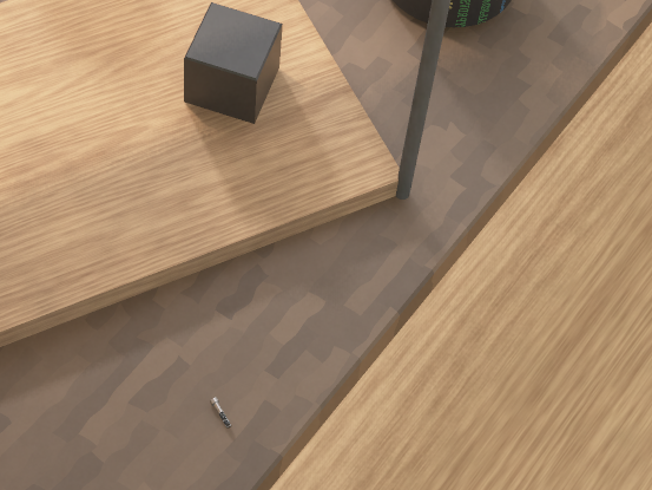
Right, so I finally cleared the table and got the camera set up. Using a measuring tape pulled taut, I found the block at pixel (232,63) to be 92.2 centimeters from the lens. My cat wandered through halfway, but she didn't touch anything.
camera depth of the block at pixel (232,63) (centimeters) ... 92.2
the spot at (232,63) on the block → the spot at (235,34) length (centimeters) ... 2.1
